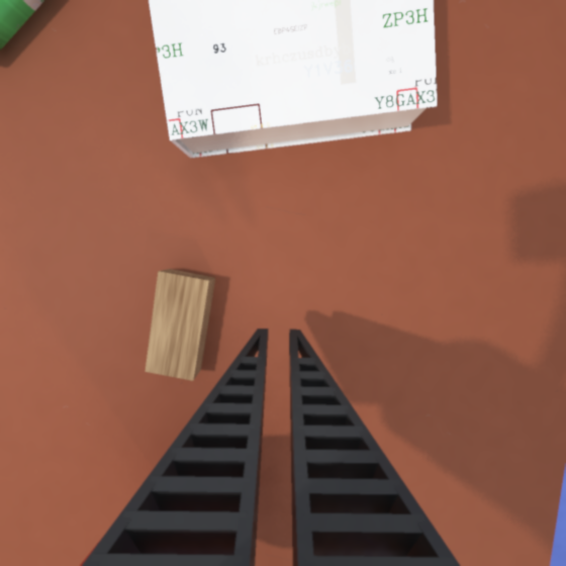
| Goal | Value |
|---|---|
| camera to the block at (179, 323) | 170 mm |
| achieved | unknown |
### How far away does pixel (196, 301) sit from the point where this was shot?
159 mm.

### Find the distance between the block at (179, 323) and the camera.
161 mm.

